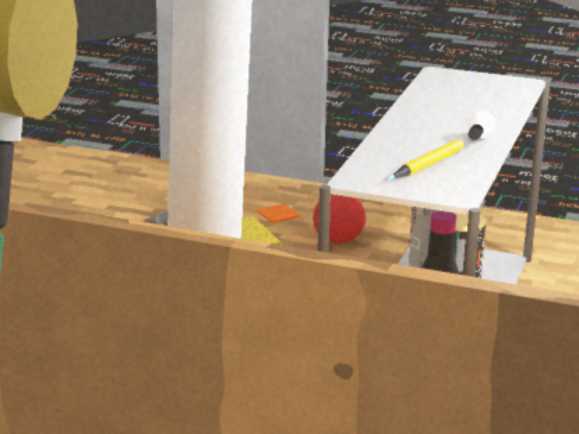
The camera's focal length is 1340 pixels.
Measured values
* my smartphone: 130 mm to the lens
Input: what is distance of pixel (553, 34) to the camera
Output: 5393 mm.
